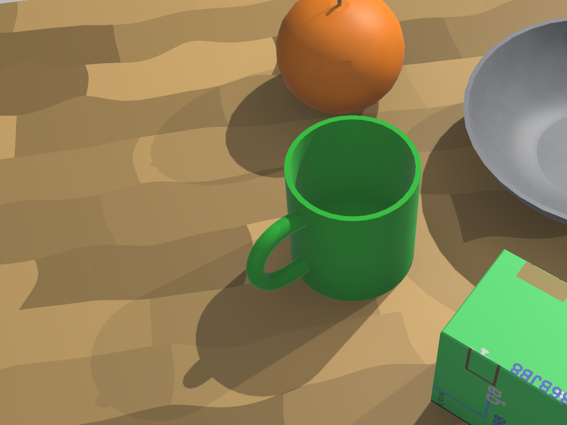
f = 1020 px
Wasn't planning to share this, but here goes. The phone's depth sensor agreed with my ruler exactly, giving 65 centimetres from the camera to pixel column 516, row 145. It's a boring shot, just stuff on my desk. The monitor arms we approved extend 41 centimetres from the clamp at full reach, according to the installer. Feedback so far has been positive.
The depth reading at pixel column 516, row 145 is 65 centimetres.
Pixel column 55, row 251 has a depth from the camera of 63 centimetres.
